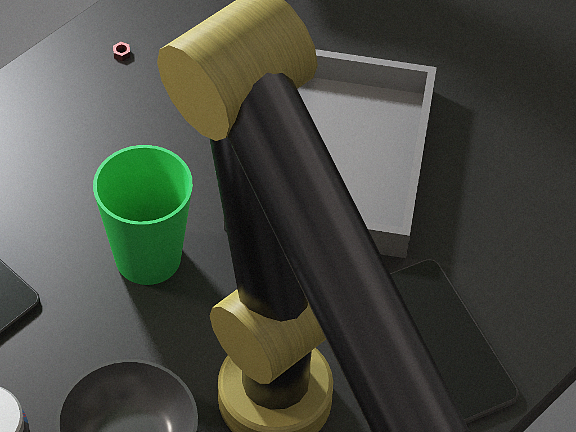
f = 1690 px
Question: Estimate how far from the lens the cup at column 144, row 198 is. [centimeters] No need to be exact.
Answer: 151 cm

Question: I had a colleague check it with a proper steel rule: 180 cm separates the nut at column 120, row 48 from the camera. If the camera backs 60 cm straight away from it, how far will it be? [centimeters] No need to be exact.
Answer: 240 cm

